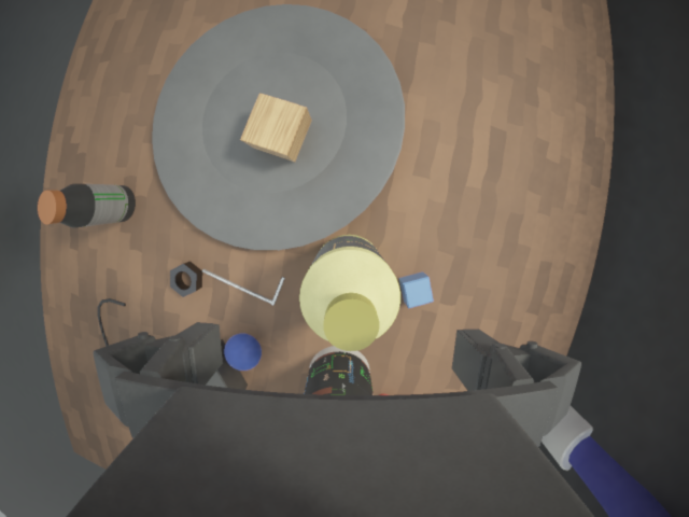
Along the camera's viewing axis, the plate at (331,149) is 12.1 inches out.
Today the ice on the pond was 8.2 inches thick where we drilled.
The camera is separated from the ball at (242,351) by 12 inches.
